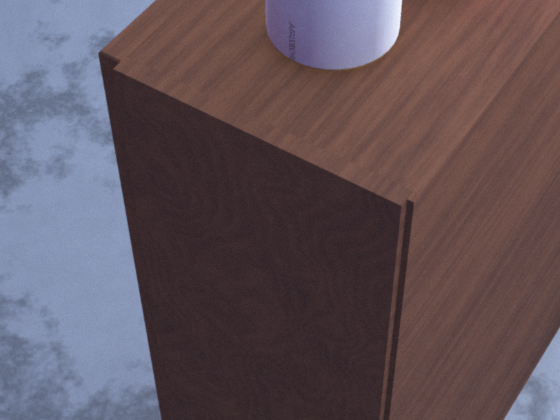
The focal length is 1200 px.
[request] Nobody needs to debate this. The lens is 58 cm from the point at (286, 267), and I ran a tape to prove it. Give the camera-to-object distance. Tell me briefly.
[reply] 58 cm, going by the figure you gave.
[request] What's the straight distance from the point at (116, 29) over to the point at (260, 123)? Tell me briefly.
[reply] 85.4 cm
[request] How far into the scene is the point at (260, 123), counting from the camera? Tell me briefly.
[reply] 52.6 cm.
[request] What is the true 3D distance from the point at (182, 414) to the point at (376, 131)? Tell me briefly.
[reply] 31.9 cm
